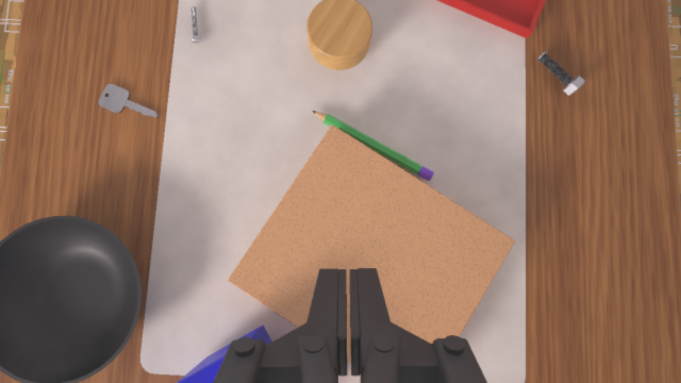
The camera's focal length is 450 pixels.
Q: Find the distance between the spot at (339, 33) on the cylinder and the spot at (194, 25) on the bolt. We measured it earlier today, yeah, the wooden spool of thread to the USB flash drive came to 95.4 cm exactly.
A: 14.7 cm.
